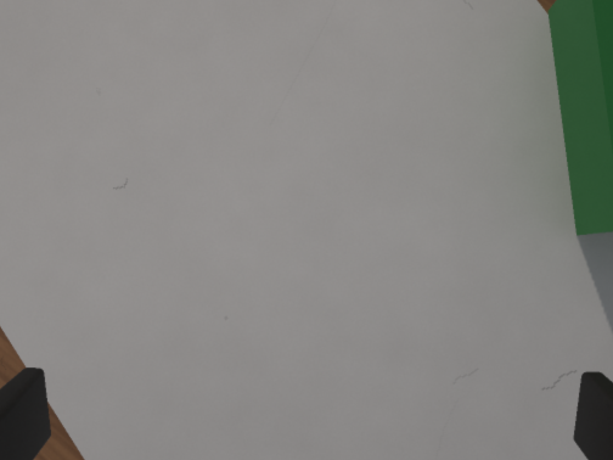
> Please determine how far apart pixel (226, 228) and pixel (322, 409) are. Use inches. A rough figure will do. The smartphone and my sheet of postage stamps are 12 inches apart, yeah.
I'd say 3 inches.
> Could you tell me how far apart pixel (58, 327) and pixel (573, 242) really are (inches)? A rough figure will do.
approx 7 inches
